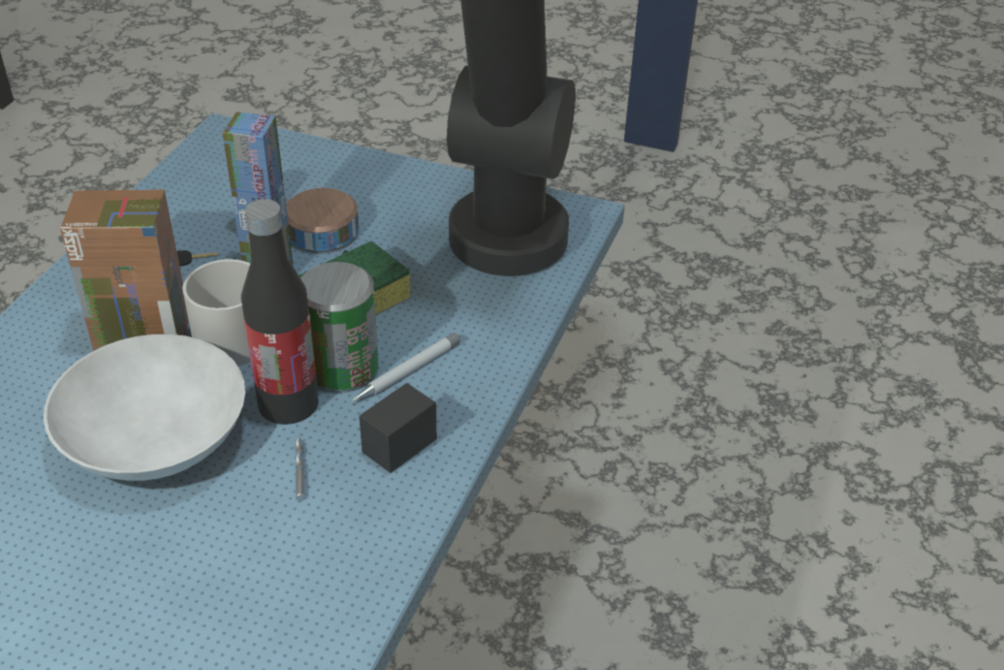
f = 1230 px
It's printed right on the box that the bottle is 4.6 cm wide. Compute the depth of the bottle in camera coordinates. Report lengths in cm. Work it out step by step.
True size ≈ 4.6 cm (as stated)
Edges: (243, 315), (307, 307)
Size in the image = √((307 − 243)² + (315 − 307)²) = 64 px
Depth = focal length × true size ÷ size in the image = 1230 × 4.6 ÷ 64 = 88.4 cm
